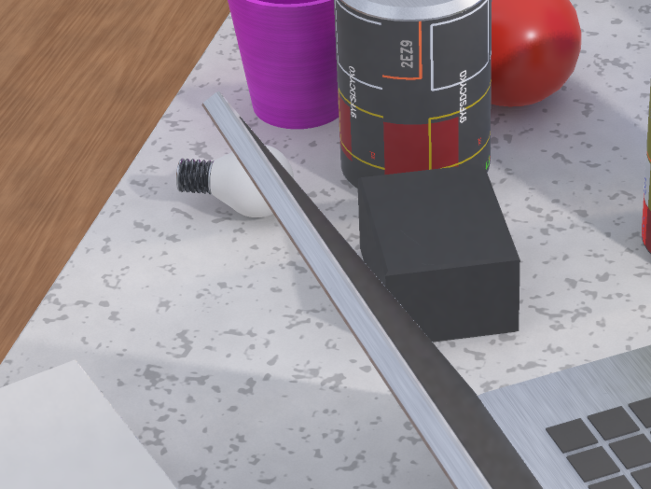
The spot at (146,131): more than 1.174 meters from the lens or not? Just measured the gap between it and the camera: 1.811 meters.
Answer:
Yes
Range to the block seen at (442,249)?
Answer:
Approx. 0.708 meters
